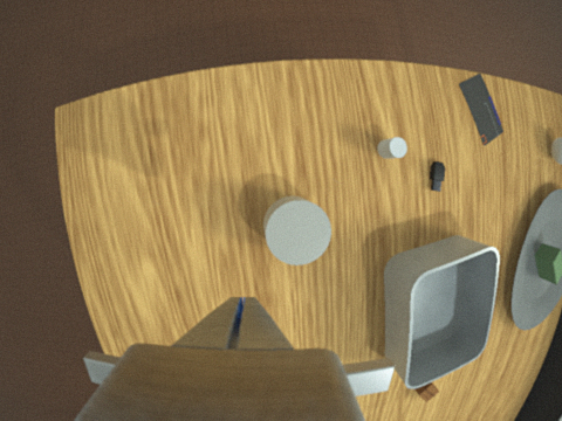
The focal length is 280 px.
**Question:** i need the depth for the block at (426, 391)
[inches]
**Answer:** Maybe 12.5in.

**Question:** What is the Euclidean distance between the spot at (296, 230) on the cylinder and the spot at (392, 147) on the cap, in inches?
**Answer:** About 4.8in.

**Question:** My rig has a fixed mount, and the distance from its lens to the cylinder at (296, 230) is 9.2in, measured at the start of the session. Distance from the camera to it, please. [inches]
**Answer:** It's 9.2in, as stated.

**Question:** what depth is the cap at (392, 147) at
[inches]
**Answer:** 9.7in.

